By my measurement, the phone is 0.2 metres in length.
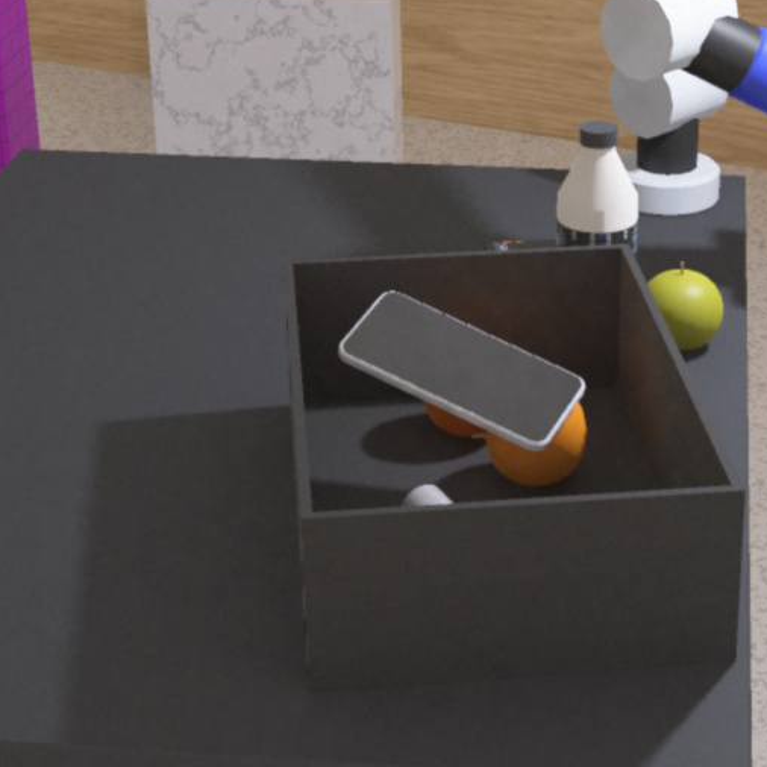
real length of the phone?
0.2 metres.
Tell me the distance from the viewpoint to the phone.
Around 1.75 metres.
